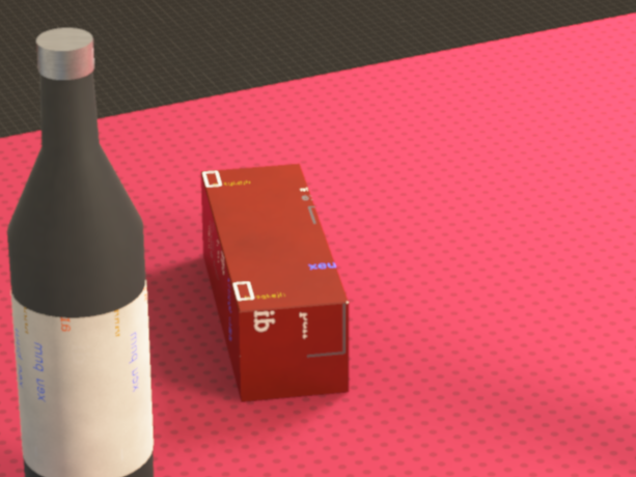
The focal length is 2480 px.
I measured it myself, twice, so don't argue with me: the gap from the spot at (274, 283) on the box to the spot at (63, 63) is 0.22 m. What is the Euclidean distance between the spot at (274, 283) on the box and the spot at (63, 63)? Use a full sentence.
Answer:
From the spot at (274, 283) on the box to the spot at (63, 63) it is 0.22 m.
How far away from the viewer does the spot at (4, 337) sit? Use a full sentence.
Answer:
Seen from the camera, the spot at (4, 337) lies at a depth of 1.22 m.
